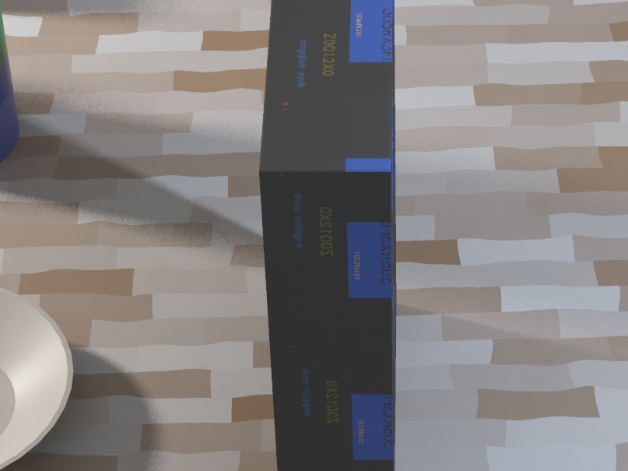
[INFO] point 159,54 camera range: 147.4 cm
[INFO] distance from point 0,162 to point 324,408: 39.2 cm
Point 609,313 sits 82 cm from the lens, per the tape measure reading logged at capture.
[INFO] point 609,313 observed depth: 82 cm
